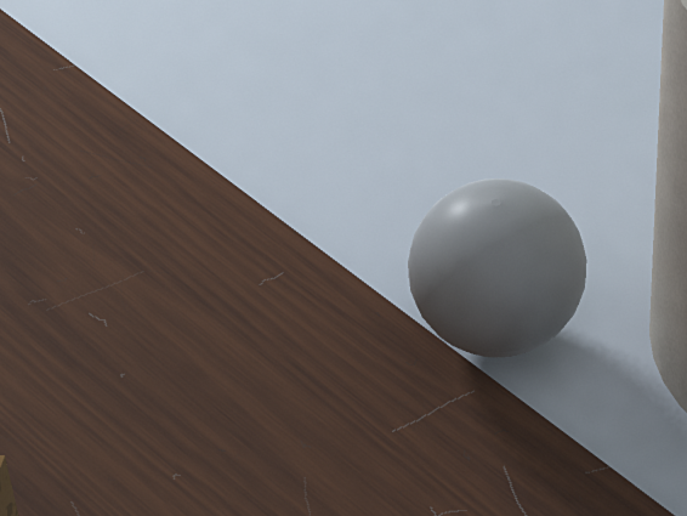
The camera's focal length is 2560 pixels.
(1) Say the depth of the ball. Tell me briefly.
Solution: Measured from the camera, the ball is 21.7 inches away.
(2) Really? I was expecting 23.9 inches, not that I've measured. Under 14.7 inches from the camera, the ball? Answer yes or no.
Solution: no
